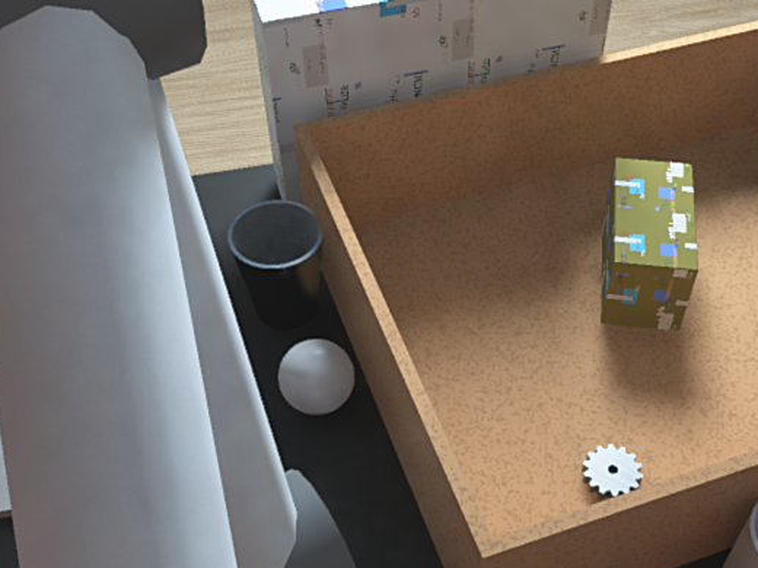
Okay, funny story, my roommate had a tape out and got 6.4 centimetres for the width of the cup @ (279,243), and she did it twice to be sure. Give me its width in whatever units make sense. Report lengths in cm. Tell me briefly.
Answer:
6.4 centimetres wide.
